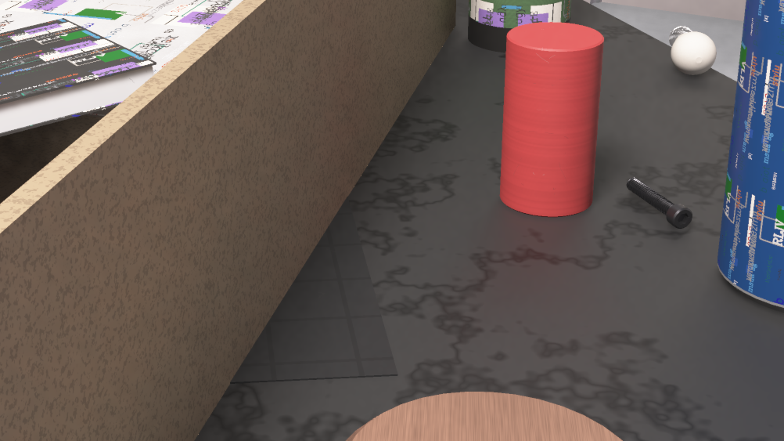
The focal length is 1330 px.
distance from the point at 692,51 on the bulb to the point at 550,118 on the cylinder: 20.3 centimeters
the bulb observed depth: 70.8 centimeters
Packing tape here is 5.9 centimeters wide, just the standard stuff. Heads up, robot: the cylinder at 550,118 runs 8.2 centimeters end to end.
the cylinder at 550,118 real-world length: 8.2 centimeters
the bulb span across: 2.4 centimeters
